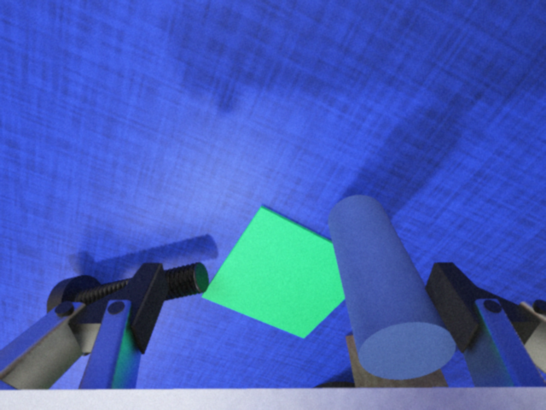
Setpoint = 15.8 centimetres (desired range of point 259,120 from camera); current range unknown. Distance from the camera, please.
16 centimetres.
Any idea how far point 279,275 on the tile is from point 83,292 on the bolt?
13.1 centimetres.
